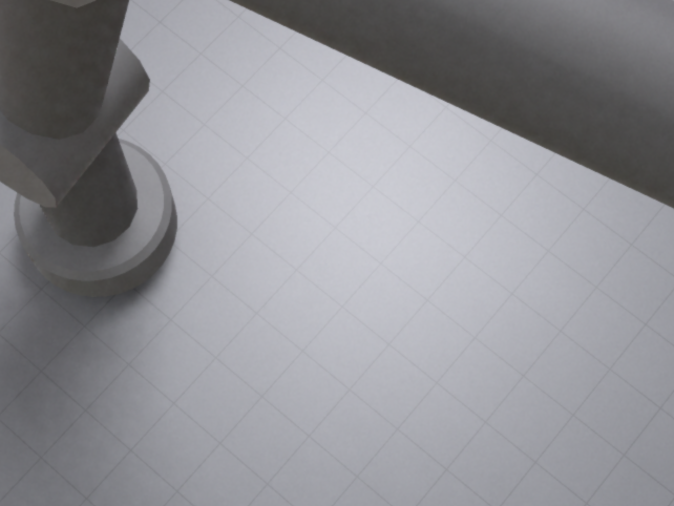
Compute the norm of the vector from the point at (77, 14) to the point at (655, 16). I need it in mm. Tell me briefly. Measured in 3D, the distance from the point at (77, 14) to the point at (655, 16) is 190 mm.
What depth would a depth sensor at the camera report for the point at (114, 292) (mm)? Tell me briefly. In camera coordinates, the point at (114, 292) has a depth of 709 mm.
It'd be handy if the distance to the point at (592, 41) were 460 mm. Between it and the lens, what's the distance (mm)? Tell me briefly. The depth of the point at (592, 41) is 326 mm.
